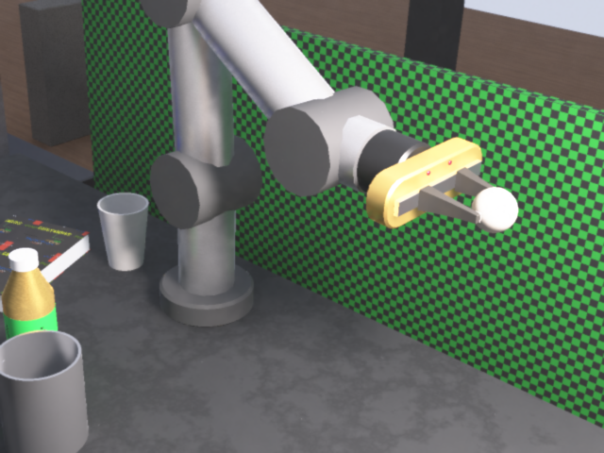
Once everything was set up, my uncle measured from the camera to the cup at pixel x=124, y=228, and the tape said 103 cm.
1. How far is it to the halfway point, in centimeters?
51.5 centimeters
